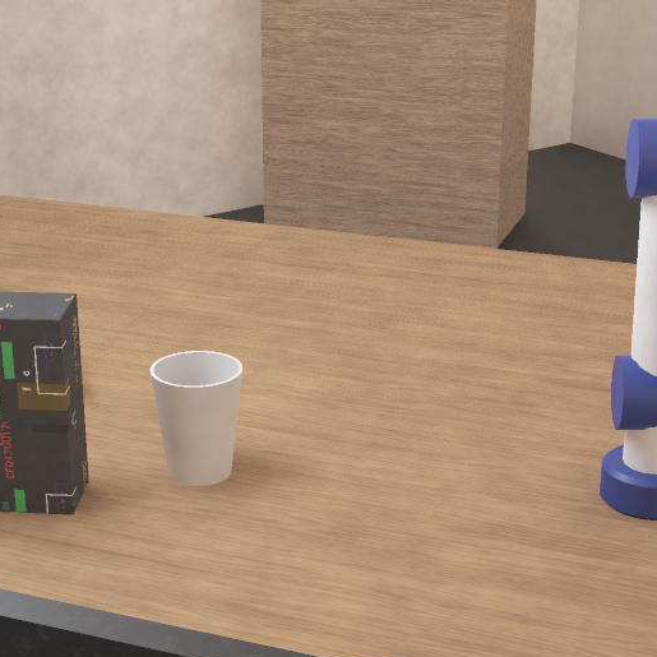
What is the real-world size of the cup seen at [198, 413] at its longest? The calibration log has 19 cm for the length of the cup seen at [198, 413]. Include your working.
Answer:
Real span ≈ 19.0 cm (given)
Answer: 19.0 cm
